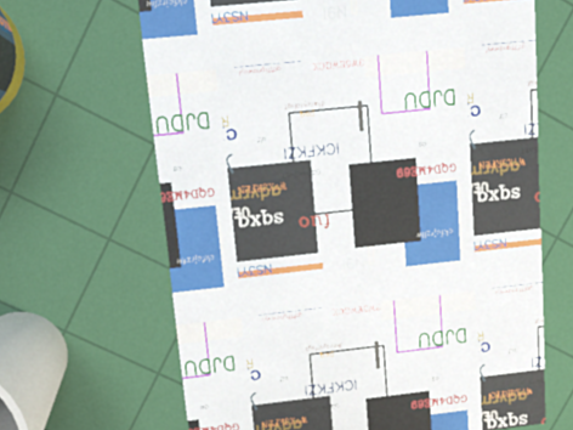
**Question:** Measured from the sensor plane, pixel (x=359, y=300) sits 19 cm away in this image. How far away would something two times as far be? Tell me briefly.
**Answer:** Going by the figure you gave, it's 38 cm.

